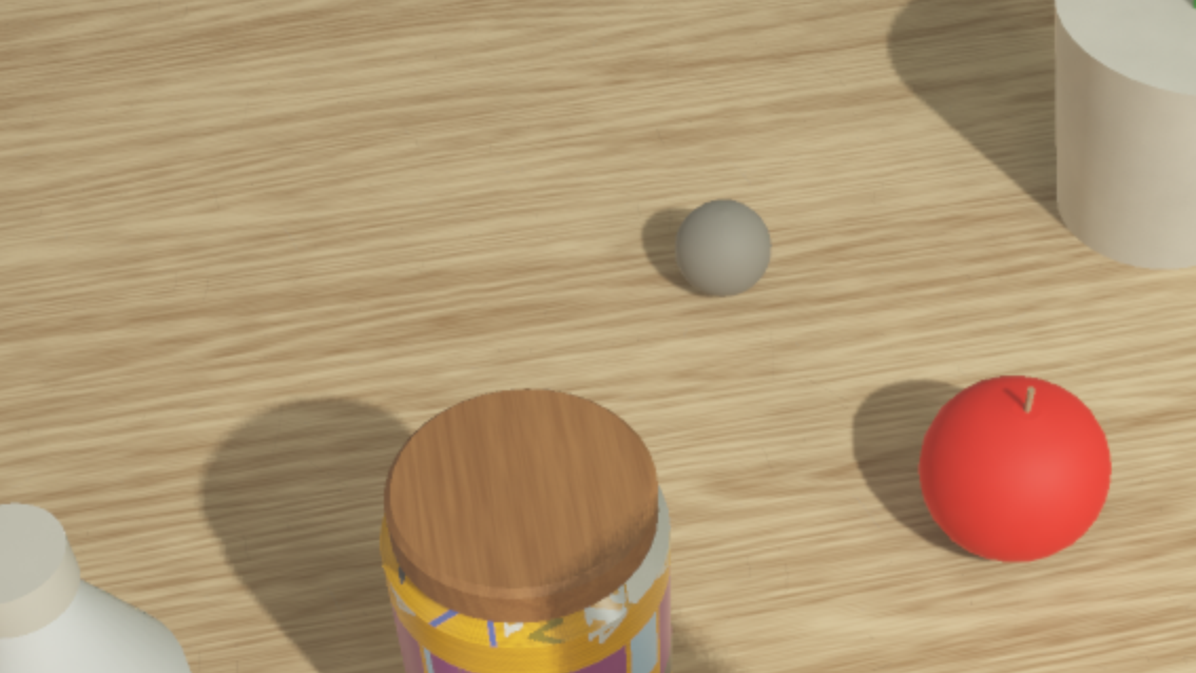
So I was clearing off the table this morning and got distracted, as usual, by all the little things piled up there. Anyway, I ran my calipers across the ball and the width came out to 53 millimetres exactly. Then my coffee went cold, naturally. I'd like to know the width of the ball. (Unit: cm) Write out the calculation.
Actual span ≈ 5.3 cm (your figure)
No estimate is needed, so the answer is 5.3 cm.
